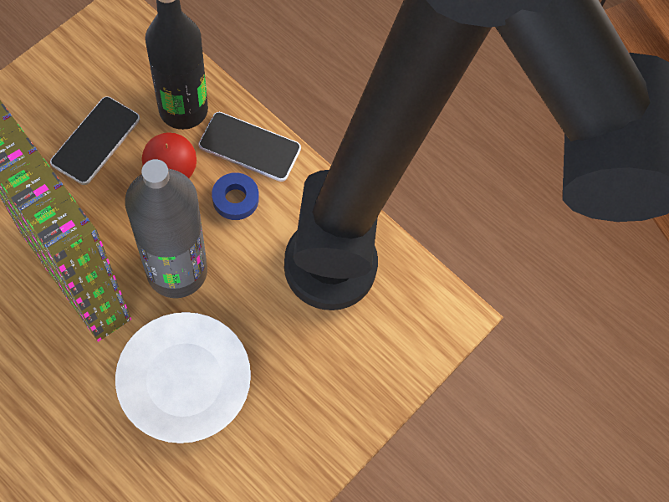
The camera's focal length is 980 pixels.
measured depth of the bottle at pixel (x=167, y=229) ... 118cm
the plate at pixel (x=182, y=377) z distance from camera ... 134.9cm
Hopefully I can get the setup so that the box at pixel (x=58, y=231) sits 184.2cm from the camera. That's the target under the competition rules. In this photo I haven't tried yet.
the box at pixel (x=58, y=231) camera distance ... 108.4cm
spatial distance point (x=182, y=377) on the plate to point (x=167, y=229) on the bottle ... 26.2cm
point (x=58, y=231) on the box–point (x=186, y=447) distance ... 38.4cm
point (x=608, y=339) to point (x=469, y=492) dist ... 51.2cm
